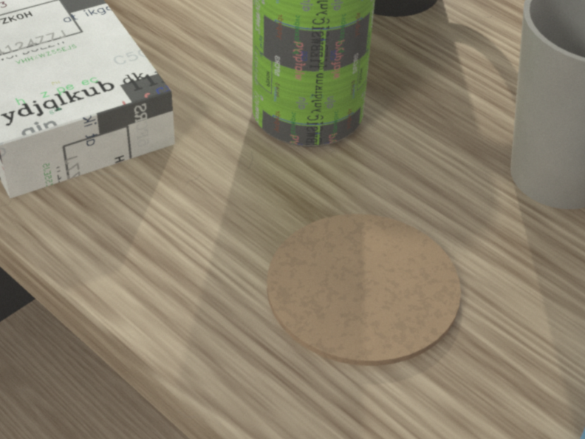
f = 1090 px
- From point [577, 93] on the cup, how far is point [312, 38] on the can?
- about 138 mm
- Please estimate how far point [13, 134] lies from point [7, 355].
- about 839 mm
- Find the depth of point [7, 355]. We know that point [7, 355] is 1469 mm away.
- 1469 mm
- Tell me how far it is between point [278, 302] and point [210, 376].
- about 58 mm
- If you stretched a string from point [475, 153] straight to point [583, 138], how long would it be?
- about 94 mm
